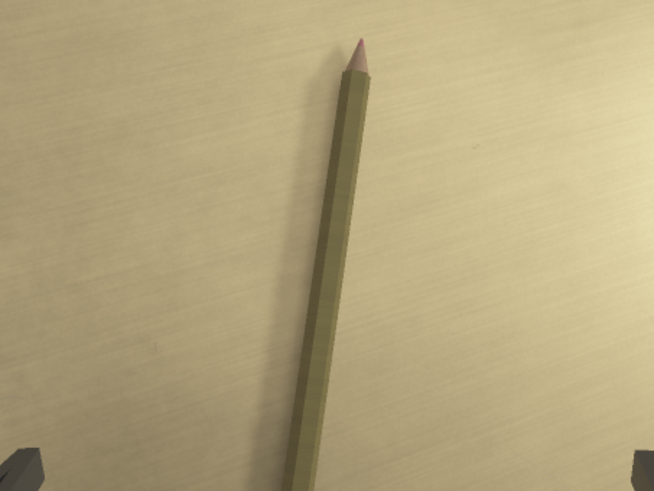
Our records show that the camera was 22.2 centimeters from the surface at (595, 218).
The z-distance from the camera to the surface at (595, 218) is 22.2 centimeters.
